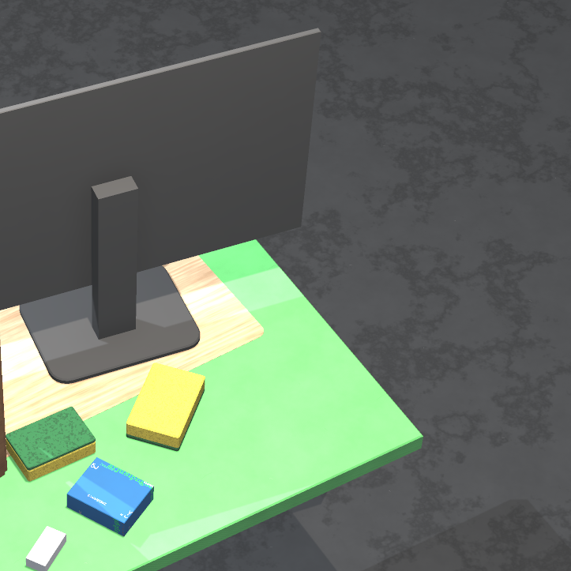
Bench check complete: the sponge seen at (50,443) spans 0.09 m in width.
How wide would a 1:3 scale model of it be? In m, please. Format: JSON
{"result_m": 0.03}
